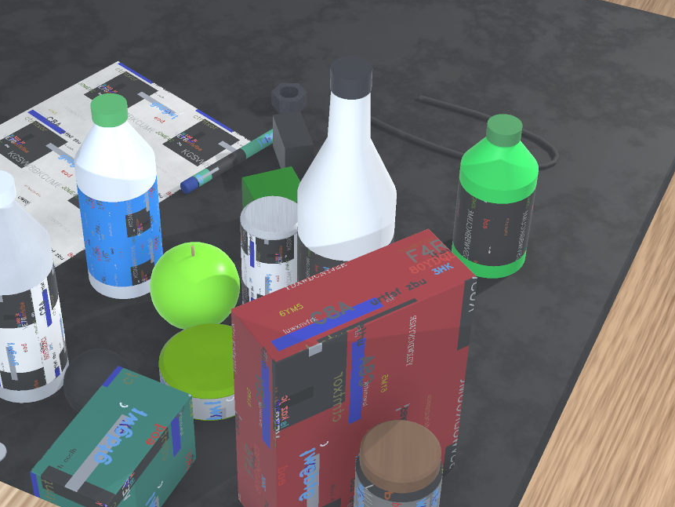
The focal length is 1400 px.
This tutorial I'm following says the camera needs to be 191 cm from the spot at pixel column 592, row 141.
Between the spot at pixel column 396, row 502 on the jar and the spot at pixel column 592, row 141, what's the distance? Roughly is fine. 60 cm
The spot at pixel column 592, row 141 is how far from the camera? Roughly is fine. 144 cm
